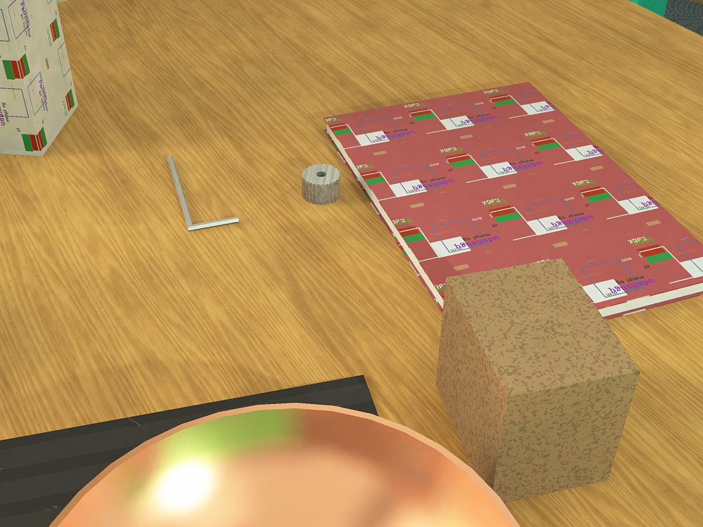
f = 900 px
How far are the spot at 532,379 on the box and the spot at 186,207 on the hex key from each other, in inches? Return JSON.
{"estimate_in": 11}

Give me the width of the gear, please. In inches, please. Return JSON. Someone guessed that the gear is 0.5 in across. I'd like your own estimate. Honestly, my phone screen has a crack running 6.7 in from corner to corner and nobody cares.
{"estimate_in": 1}

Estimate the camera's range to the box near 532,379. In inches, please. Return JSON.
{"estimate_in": 13.9}

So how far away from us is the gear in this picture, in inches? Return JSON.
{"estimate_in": 22}

